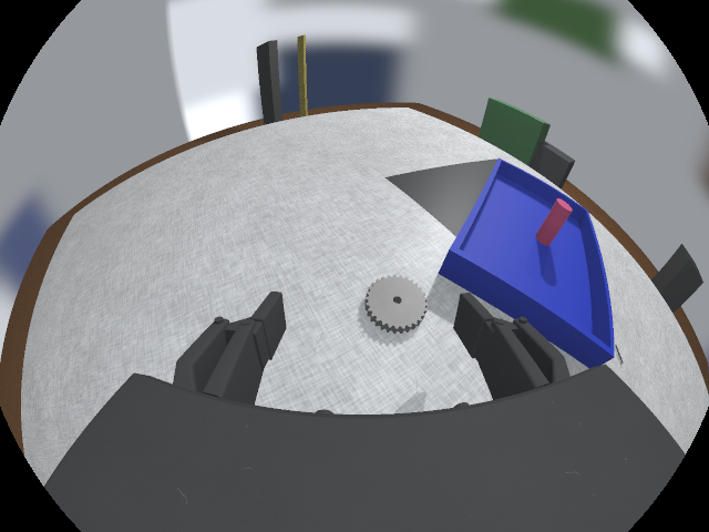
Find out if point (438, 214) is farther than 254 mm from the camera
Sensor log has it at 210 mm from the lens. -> No.
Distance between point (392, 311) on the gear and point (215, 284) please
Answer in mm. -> About 123 mm.
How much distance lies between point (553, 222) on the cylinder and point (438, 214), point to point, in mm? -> About 121 mm.
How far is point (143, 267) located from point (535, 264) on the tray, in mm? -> About 356 mm.
